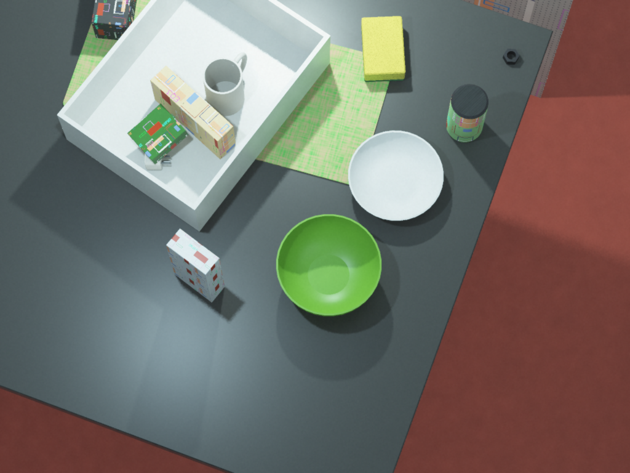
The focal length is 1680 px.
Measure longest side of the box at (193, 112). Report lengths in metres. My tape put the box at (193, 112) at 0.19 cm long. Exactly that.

0.19 cm can't be right. It looks like about 0.19 m.

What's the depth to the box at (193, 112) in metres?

2.96 m

